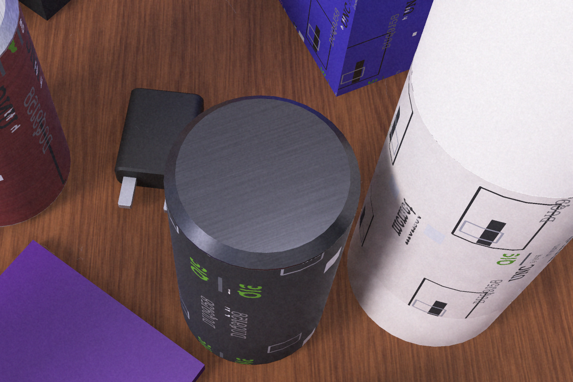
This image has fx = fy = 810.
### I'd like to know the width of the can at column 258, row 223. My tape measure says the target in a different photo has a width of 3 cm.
That'd be about 6 cm.

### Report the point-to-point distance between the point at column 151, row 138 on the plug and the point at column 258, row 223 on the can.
I'd say 15 cm.

